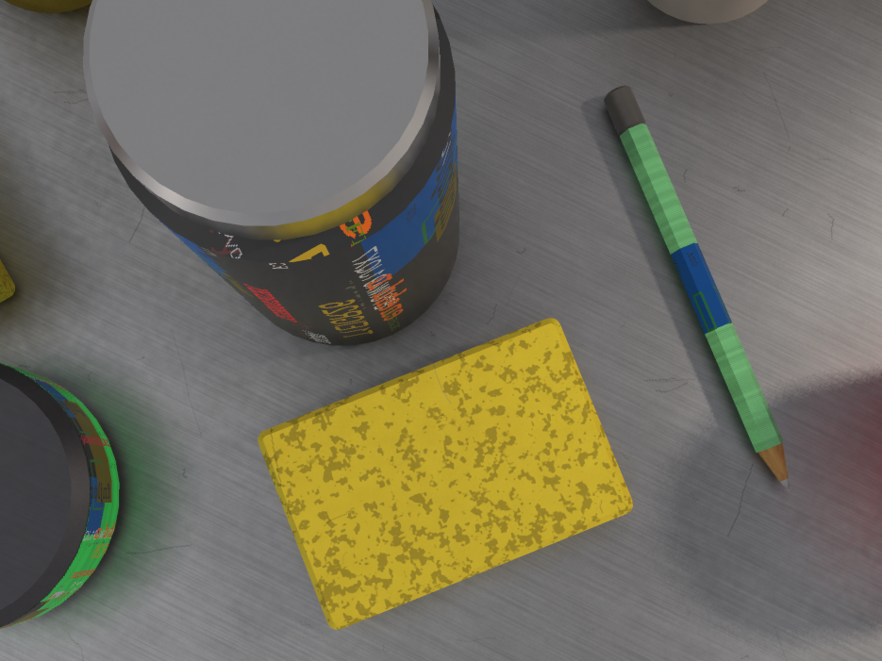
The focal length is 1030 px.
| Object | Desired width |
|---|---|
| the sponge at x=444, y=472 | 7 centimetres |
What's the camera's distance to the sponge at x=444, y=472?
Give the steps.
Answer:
True size ≈ 6.4 cm
Edge pixels: (405, 375), (483, 571)
Size in the image = √((483 - 405)² + (571 - 375)²) = 211 px
Depth = focal length × true size / size in the image = 1030 × 6.4 / 211 = 31.2 cm
